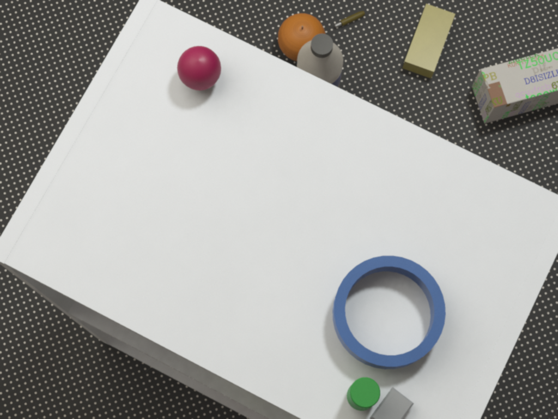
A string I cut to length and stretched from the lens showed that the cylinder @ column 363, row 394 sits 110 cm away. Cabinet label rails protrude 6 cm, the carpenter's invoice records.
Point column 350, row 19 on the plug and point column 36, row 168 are 64 cm apart.
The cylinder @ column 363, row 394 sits 110 cm from the camera.
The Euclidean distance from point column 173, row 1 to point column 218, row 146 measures 94 cm.
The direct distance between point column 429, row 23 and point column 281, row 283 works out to 99 cm.
